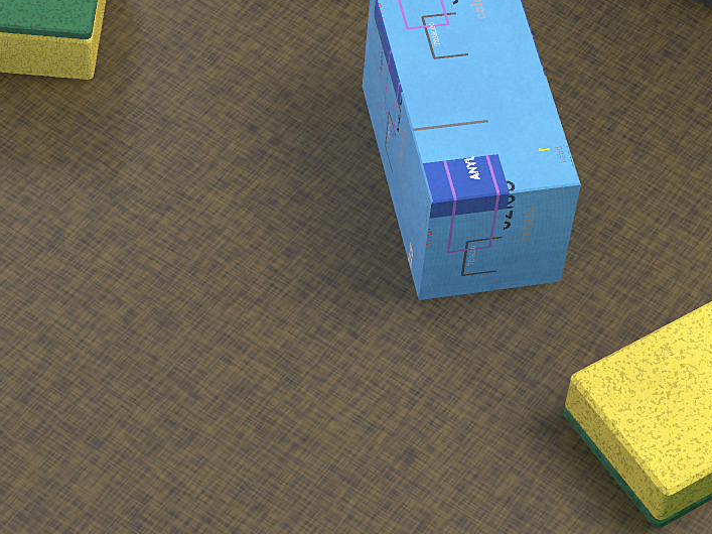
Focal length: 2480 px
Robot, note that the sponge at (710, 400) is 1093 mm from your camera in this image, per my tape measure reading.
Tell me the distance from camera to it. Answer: 1093 mm
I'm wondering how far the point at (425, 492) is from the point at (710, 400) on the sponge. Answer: approx. 132 mm
